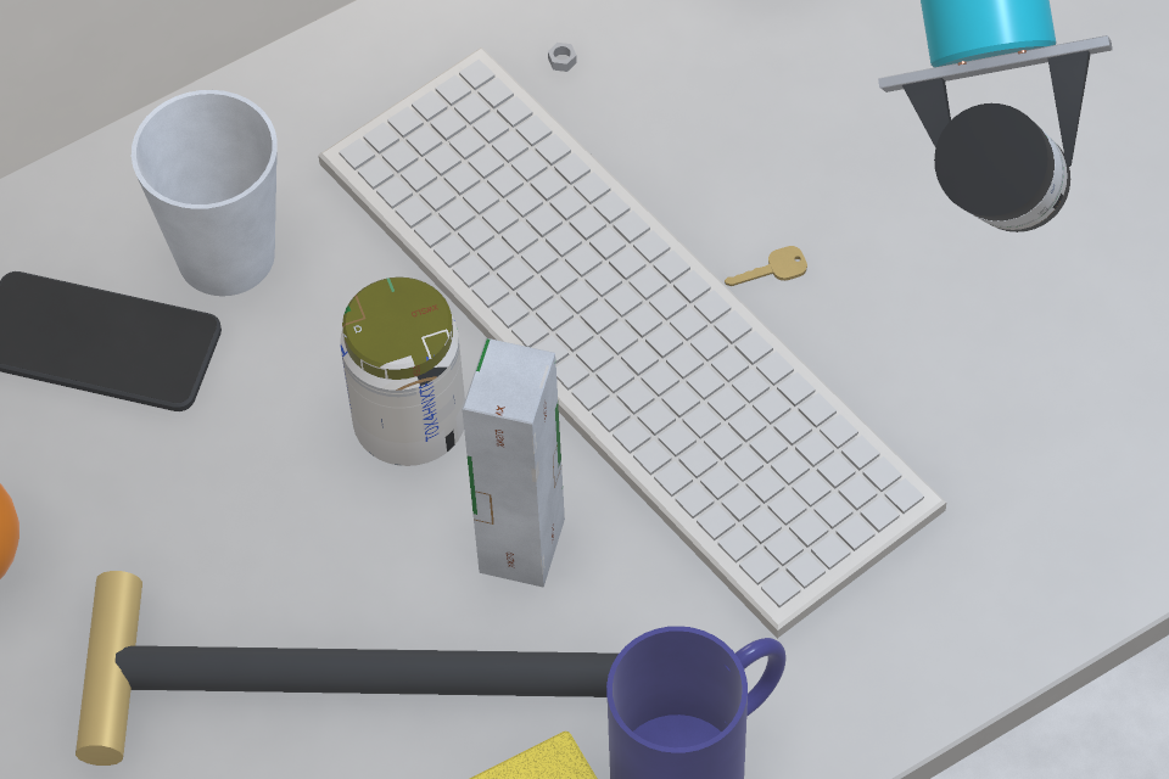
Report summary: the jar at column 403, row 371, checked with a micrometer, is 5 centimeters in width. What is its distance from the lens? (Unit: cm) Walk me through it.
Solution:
Real size = 5.0 cm (as stated)
Opposite edges: (346, 377), (460, 365)
Apparent size = √((460 − 346)² + (377 − 365)²) = 115 px
Focal length ≈ 3340 px
Depth = focal length × real size / apparent size = 3340 × 5.0 / 115 = 145.2 cm
